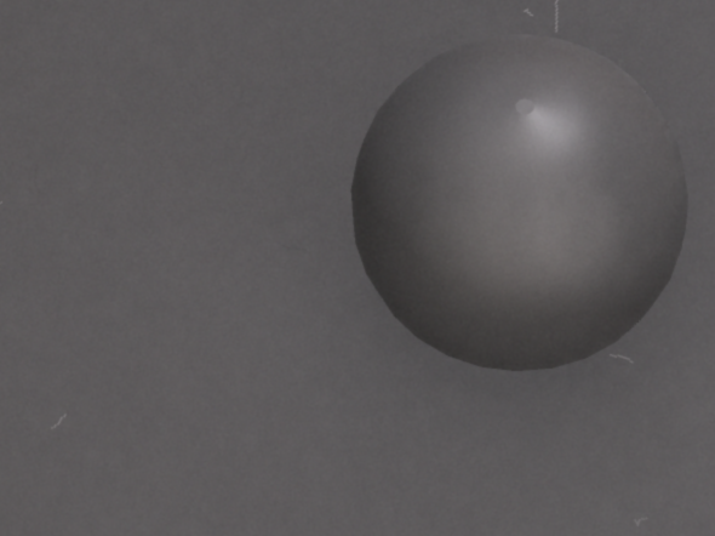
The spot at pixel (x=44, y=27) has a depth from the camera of 43.4 cm.
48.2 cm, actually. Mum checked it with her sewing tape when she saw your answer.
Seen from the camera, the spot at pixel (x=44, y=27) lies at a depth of 48.2 cm.
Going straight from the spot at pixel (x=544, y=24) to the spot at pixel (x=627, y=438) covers 11.9 cm.
